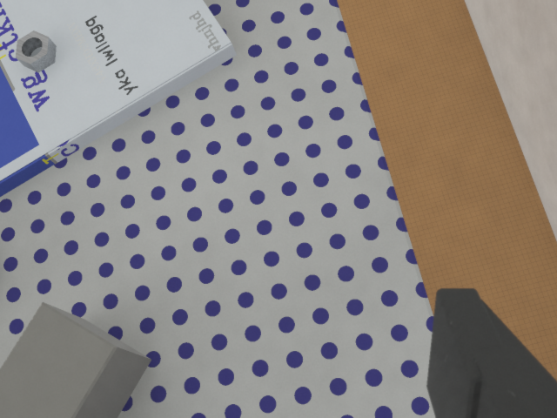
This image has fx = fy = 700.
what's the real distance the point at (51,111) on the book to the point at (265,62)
4.9 in

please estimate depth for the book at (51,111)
15.8 in

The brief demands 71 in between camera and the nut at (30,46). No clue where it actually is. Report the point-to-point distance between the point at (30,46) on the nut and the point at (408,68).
39.9 in

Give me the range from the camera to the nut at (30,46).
16.2 in

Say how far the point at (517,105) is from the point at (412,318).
37.5 in

